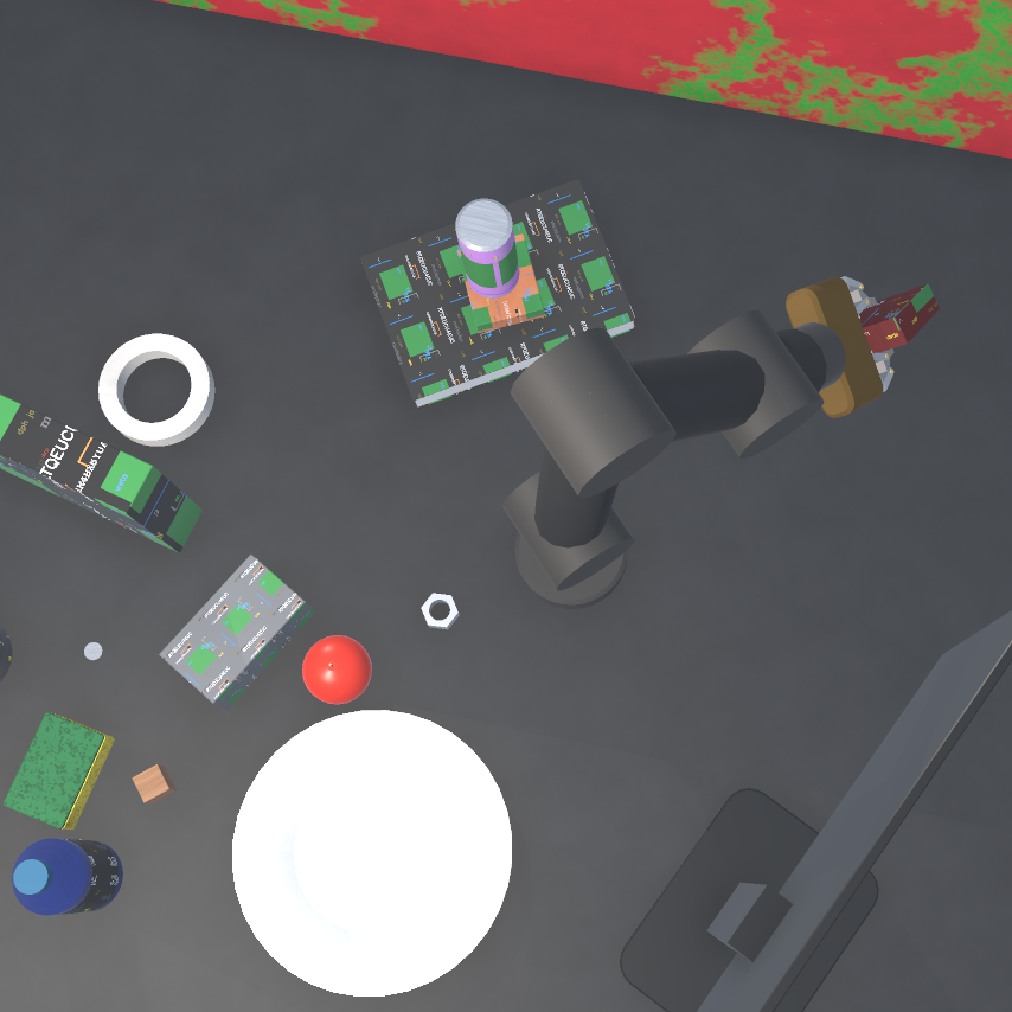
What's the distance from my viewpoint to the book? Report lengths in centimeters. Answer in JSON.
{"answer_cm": 167}
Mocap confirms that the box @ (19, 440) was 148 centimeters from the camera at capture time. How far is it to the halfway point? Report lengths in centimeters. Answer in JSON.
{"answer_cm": 74}
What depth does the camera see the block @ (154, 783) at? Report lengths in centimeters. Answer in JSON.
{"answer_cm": 157}
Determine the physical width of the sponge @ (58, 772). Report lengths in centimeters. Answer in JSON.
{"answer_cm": 7}
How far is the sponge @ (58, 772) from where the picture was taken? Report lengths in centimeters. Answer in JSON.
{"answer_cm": 156}
